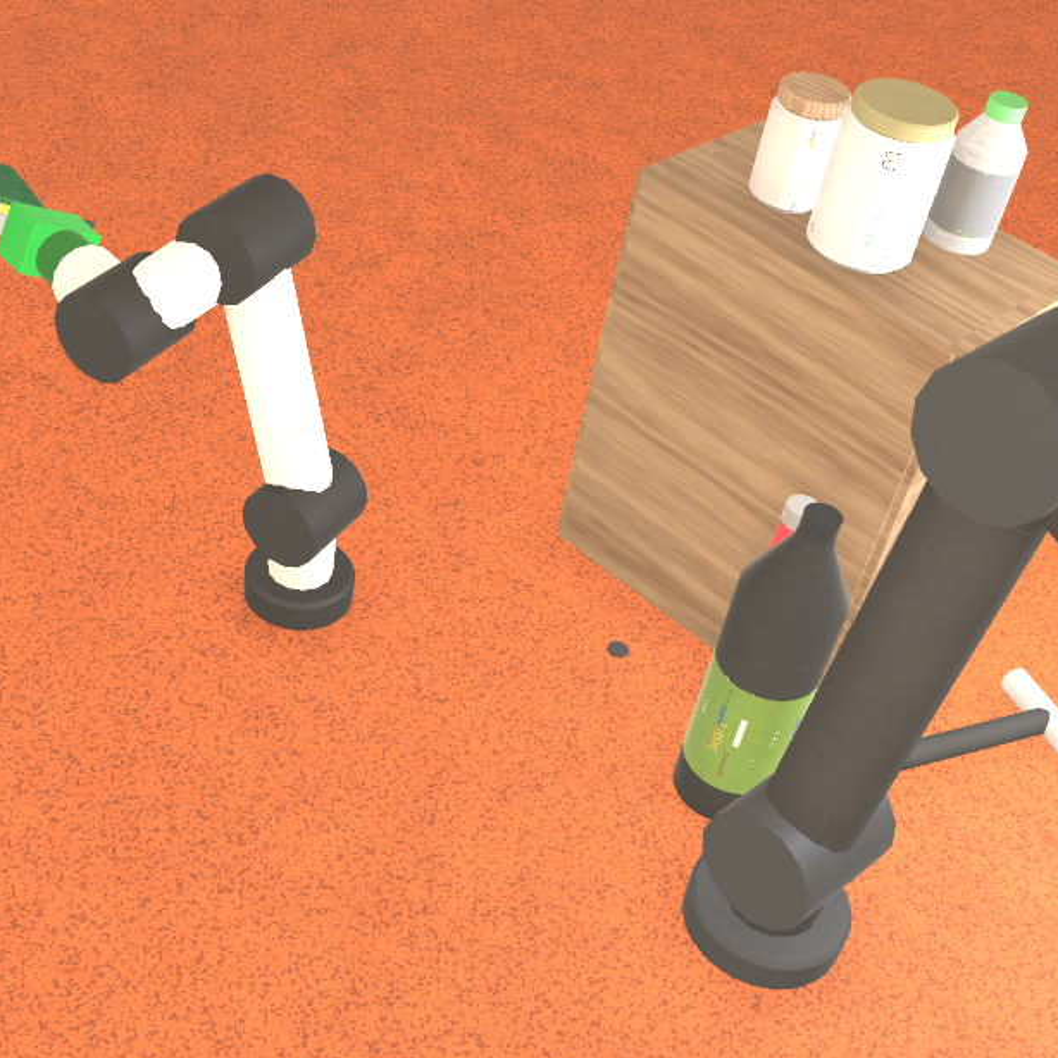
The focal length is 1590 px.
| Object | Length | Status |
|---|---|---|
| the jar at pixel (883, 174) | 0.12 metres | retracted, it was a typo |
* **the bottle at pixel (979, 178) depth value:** 1.27 metres.
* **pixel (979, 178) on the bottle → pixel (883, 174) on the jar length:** 0.11 metres.
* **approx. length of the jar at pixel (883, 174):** 0.14 metres.
